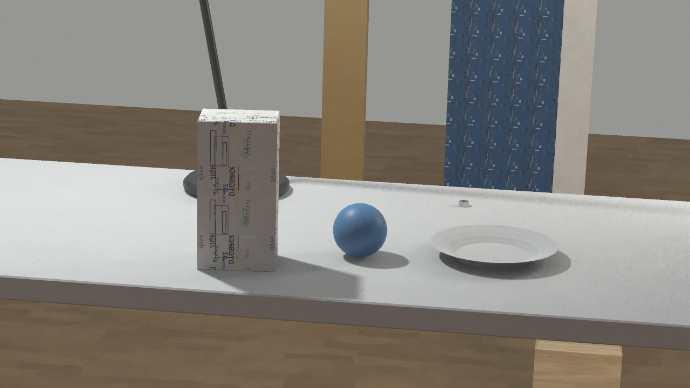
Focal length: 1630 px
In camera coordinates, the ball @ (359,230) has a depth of 1.96 m.
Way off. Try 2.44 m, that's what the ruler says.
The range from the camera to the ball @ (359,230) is 2.44 m.
